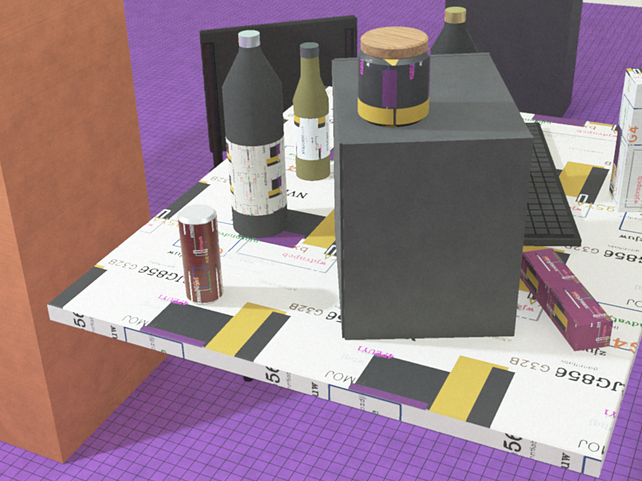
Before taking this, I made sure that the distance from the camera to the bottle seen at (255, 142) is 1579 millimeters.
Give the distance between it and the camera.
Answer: 1579 millimeters
